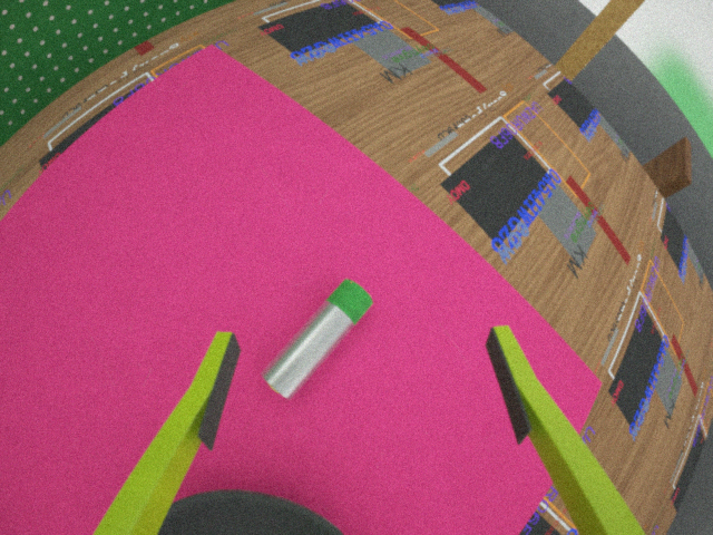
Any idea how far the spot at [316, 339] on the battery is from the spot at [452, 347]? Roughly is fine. Around 9 cm
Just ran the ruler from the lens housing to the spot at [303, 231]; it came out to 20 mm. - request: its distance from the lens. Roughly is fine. I think there's been a mix-up: it looks like 20 cm, not 20 mm.
